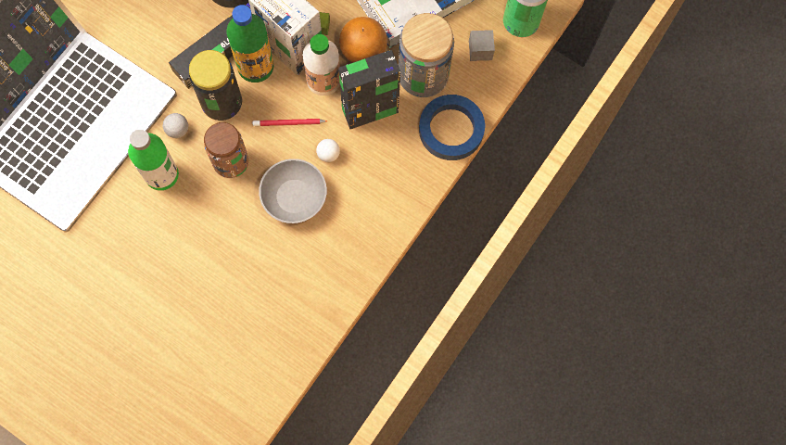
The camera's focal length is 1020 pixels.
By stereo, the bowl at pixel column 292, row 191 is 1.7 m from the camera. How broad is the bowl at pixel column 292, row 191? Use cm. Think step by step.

Distance from the camera ≈ 170.0 cm, as given
Edge pixels: (269, 168), (315, 213)
Size in the image = √((315 - 269)² + (213 - 168)²) = 64 px
Actual size = distance from the camera · size in the image / focal length = 170.0 · 64 / 1020 = 10.7 cm
